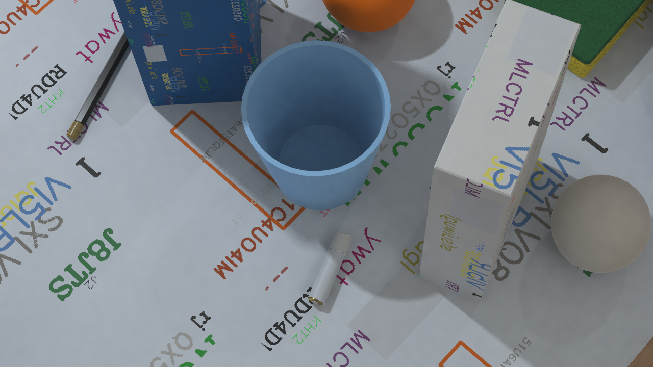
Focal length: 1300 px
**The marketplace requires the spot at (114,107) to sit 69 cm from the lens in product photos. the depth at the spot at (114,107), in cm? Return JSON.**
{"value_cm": 82}

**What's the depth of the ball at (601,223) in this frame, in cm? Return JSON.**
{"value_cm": 72}

